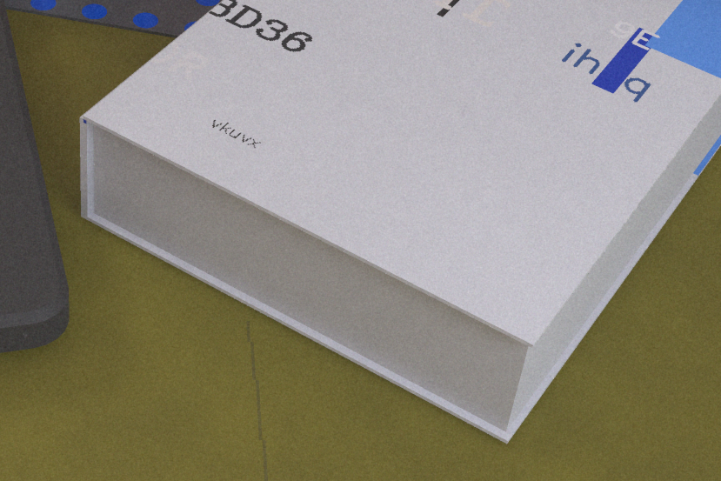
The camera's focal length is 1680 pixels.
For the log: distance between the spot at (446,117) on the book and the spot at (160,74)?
6.8 cm
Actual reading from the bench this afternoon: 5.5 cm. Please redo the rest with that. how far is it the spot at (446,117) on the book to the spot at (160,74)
5.5 cm
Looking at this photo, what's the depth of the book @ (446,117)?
31.8 cm
